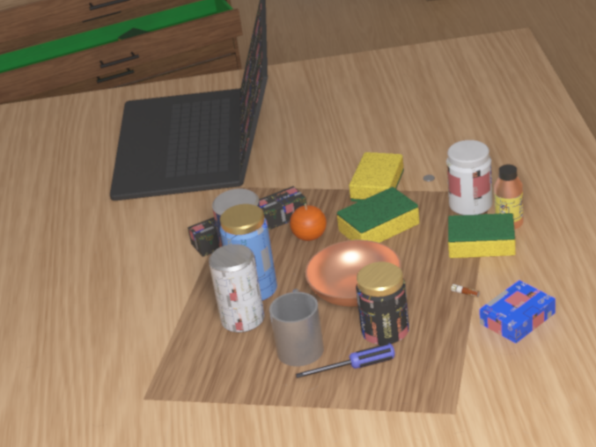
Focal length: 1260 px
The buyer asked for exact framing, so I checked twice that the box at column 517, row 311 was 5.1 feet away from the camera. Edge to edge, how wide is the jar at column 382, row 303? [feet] 0.2 feet
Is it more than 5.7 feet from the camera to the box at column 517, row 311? no
